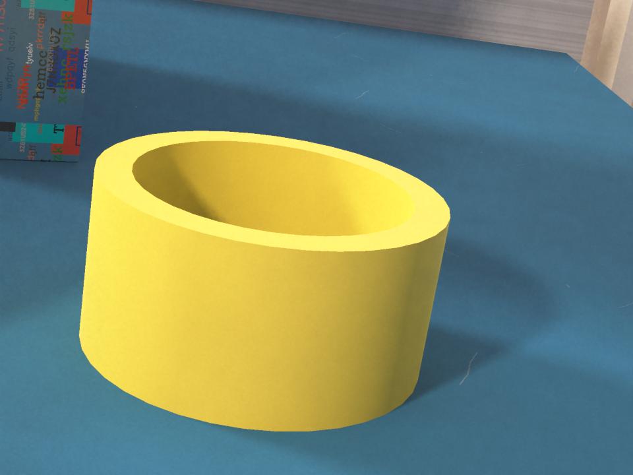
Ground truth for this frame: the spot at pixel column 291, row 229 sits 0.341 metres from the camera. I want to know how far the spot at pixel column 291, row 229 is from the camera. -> 0.341 metres
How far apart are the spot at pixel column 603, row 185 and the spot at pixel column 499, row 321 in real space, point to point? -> 0.18 metres
